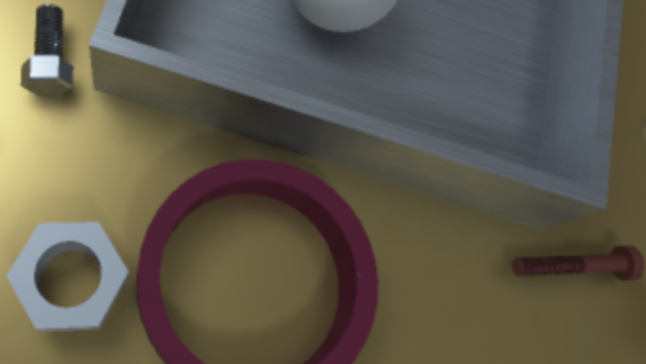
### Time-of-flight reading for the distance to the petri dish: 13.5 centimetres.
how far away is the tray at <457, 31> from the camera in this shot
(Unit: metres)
Approximately 0.337 m.

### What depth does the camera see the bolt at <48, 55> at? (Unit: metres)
Approximately 0.266 m.

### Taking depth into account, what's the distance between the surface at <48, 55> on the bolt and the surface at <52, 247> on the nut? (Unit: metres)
Approximately 0.082 m.

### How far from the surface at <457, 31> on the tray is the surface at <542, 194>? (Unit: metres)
Approximately 0.097 m.

